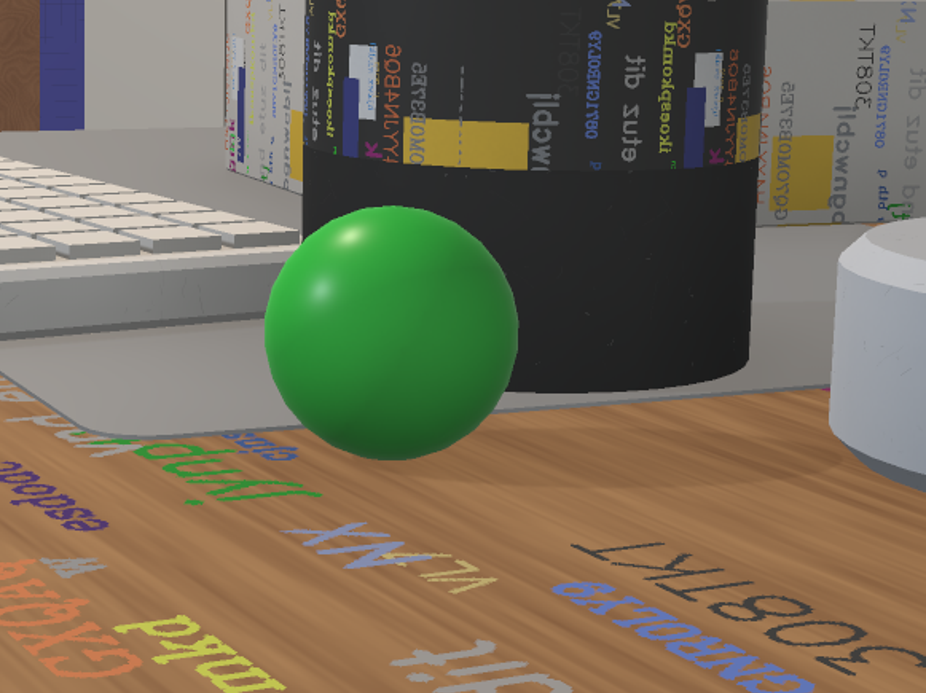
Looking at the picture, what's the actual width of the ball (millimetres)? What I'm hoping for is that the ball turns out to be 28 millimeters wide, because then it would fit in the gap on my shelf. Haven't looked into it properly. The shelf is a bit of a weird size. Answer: About 39 millimetres.
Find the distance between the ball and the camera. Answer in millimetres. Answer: Roughly 343 millimetres from the viewpoint.
